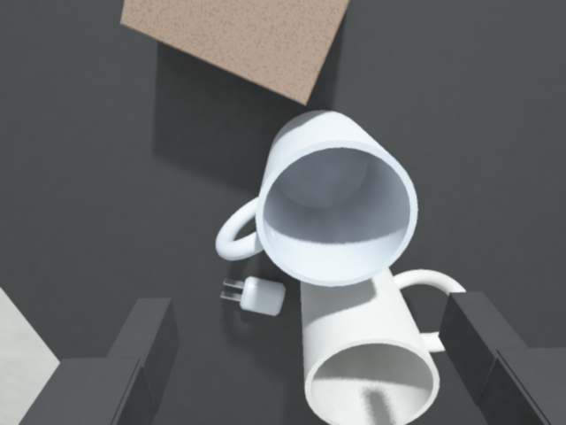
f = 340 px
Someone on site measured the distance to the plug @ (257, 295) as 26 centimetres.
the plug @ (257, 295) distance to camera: 26 centimetres
